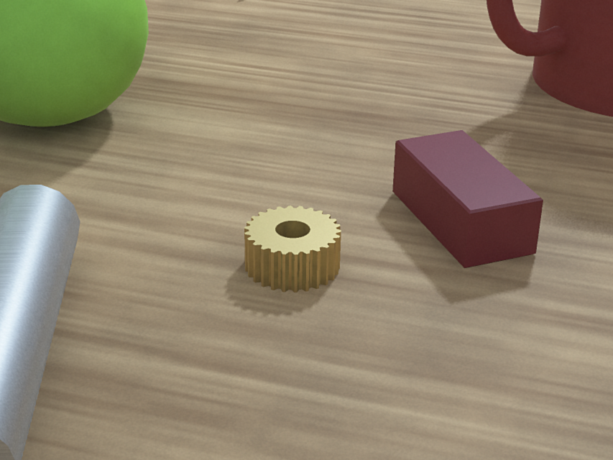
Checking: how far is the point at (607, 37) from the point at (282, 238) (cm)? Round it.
18
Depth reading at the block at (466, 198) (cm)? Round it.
35
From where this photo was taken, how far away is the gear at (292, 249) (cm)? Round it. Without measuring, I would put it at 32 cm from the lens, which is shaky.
34
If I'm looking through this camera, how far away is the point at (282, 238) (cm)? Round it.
34
